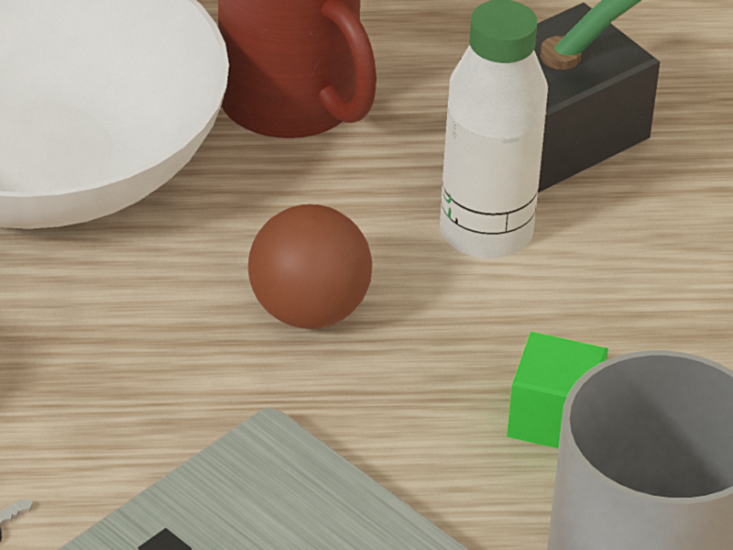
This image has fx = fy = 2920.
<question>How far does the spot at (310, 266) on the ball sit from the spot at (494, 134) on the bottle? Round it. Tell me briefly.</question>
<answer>About 0.1m.</answer>
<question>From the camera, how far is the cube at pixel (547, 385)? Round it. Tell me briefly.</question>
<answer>Roughly 1.3m.</answer>
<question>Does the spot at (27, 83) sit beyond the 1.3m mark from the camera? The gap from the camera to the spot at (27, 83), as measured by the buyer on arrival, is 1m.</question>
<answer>Nope</answer>
